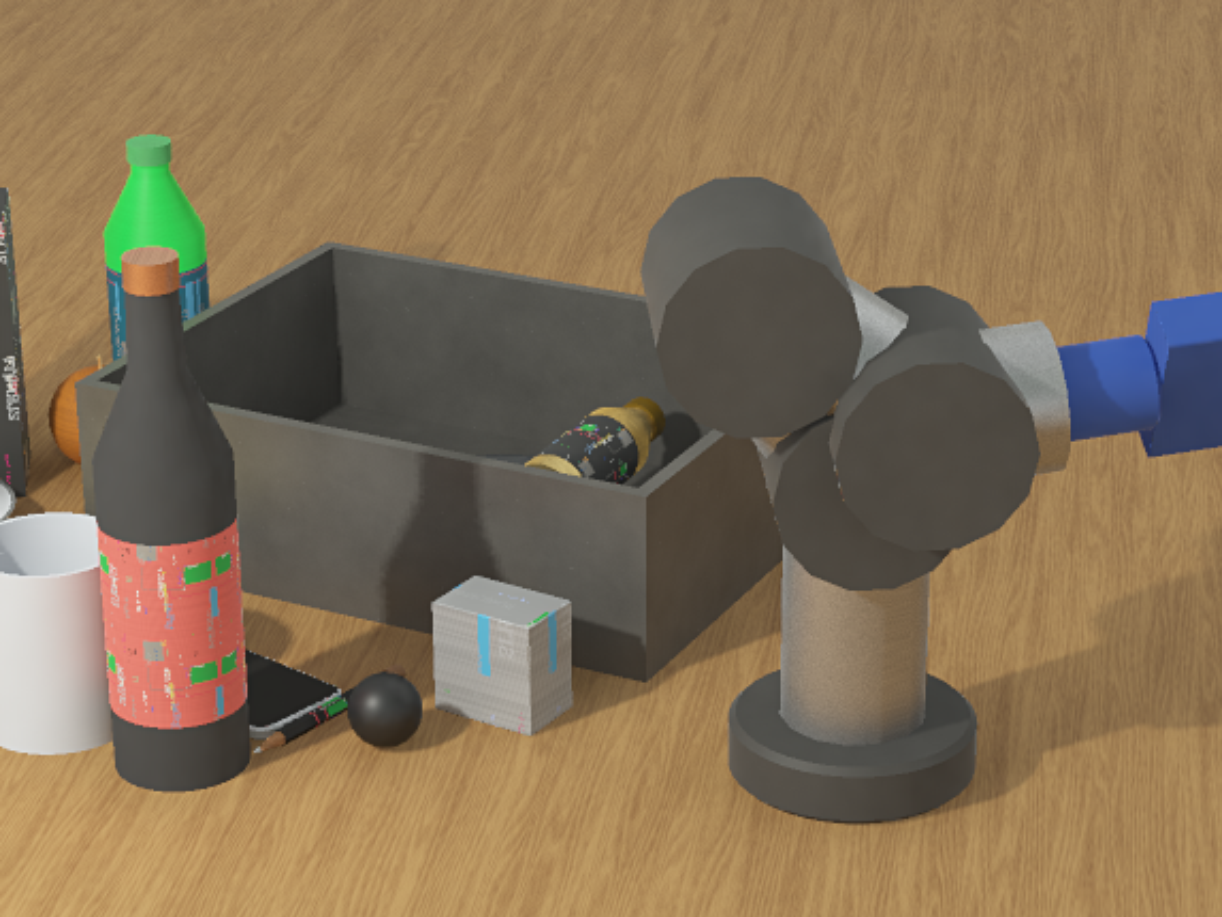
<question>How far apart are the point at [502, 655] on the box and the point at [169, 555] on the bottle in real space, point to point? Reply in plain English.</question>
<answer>The direct distance between the point at [502, 655] on the box and the point at [169, 555] on the bottle works out to 0.21 m.</answer>
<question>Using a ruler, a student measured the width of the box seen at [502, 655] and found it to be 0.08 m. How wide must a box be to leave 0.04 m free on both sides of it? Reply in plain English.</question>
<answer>Going by the figure you gave, it's 0.16 m.</answer>
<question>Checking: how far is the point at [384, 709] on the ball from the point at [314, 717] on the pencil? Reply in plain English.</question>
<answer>From the point at [384, 709] on the ball to the point at [314, 717] on the pencil it is 0.06 m.</answer>
